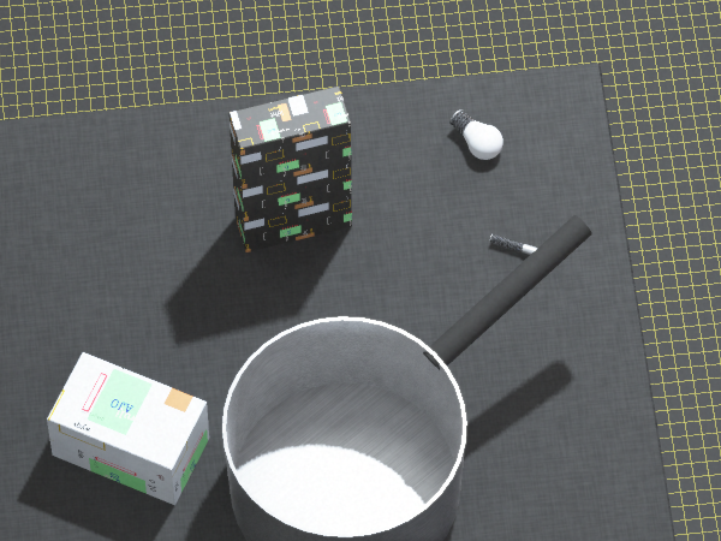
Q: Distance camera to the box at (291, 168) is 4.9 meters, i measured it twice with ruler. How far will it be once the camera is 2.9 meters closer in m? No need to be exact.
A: 2 meters.
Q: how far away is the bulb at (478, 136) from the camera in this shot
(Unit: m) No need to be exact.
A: Roughly 5.1 meters.
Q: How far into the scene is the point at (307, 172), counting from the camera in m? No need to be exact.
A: Roughly 4.9 meters.
